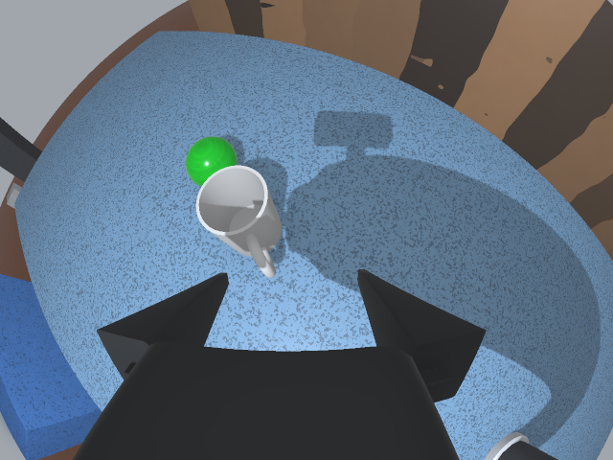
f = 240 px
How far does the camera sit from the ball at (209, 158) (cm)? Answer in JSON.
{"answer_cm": 24.7}

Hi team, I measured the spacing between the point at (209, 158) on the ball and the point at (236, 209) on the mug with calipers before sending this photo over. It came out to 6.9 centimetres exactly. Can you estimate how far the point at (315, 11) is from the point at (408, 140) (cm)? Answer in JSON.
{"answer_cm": 47.4}

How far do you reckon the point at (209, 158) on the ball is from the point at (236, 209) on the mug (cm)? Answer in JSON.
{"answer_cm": 6.9}

